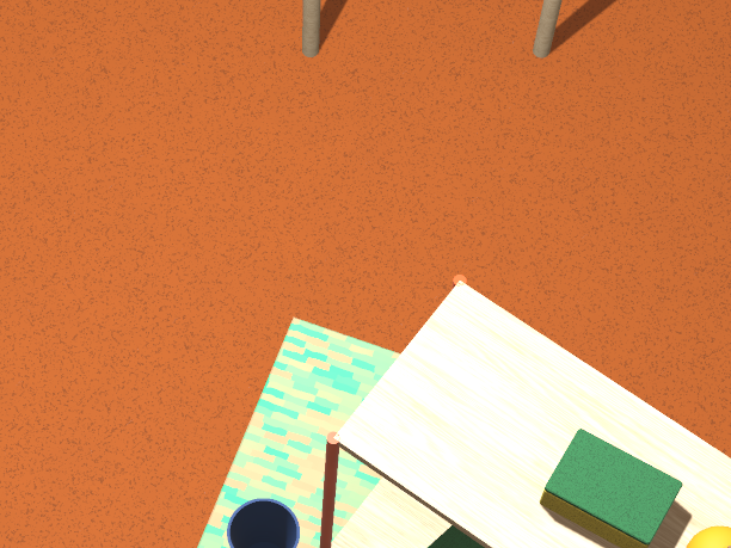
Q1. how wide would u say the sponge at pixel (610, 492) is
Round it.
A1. 0.1 m

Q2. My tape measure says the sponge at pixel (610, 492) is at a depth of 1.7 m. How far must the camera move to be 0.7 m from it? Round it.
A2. 1 m

